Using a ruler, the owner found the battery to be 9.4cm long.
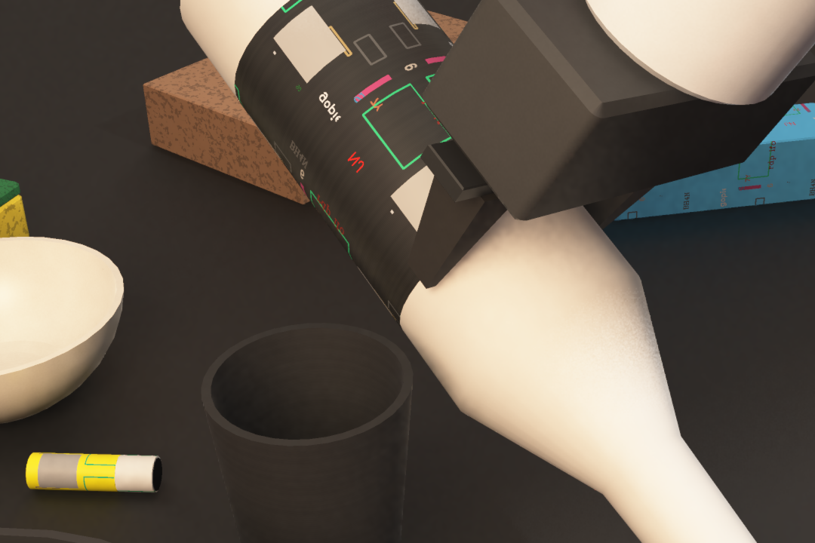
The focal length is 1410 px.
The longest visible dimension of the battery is 9.4cm.
